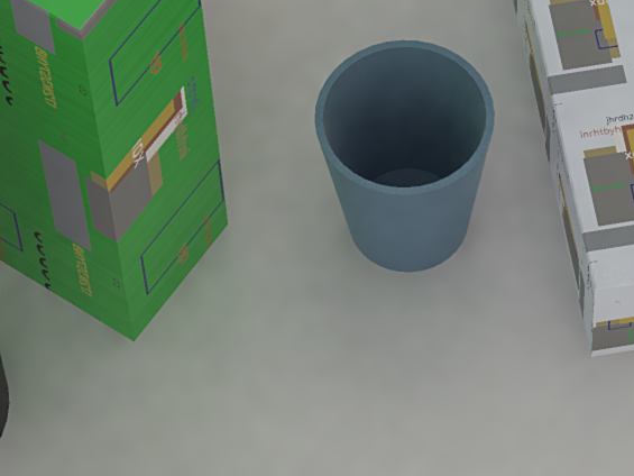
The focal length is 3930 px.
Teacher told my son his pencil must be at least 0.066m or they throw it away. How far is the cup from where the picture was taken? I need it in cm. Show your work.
True size ≈ 6.2 cm
Edges: (332, 180), (493, 125)
Size in pixels = √((493 - 332)² + (180 - 125)²) = 170 px
Depth = focal length × true size / size in pixels = 3930 × 6.2 / 170 = 143.3 cm
